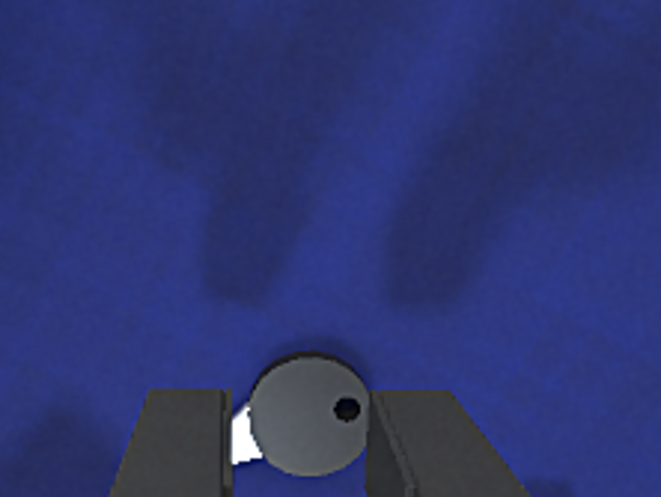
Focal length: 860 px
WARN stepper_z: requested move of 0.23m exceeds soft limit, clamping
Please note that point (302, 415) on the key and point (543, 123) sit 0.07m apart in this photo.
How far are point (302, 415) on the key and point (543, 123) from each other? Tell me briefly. Straight-line distance, point (302, 415) on the key to point (543, 123): 0.07m.
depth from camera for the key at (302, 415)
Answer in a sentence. Relative to the camera, the key at (302, 415) sits at a depth of 0.163m.
